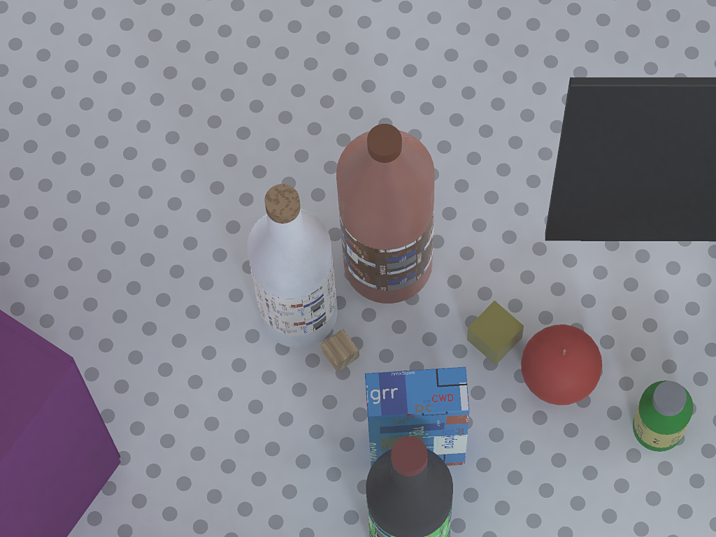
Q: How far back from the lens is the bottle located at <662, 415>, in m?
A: 2.07 metres
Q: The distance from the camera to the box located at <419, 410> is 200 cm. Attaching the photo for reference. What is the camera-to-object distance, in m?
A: 2 metres
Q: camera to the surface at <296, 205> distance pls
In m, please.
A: 1.95 metres
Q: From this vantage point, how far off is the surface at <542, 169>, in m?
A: 2.28 metres
